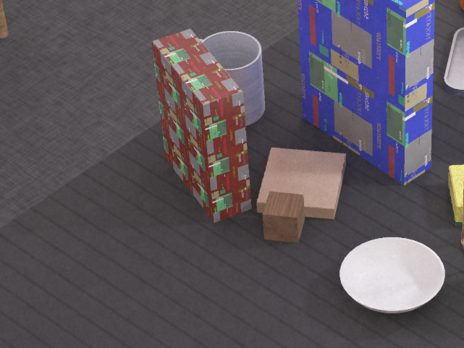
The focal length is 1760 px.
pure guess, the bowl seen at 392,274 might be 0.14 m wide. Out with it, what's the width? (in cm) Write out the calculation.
Distance ≈ 231.2 cm
Edges: (340, 275), (444, 275)
Size in the image = 444 - 340 = 104 px
True size = distance · size in the image / focal length = 231.2 · 104 / 1760 = 13.7 cm
